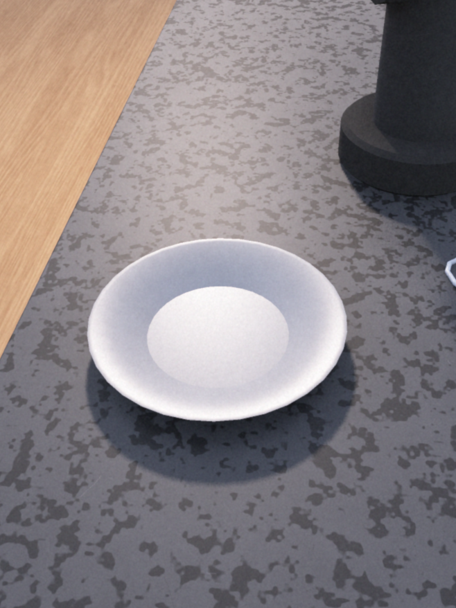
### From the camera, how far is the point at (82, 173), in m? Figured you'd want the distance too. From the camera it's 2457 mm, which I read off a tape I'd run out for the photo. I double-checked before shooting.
2.457 m

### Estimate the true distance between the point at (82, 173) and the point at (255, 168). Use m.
1.804 m

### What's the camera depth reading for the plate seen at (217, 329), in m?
0.576 m

